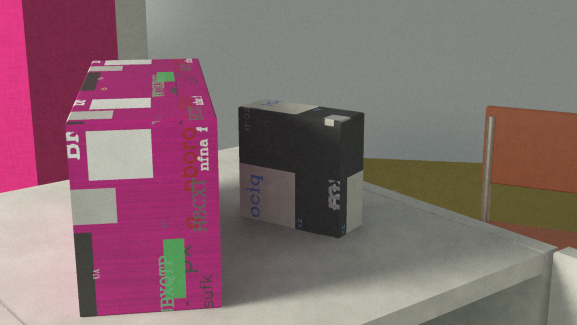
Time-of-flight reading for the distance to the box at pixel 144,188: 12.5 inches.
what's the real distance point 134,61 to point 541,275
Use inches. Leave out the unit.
9
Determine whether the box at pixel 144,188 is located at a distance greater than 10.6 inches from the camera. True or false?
True
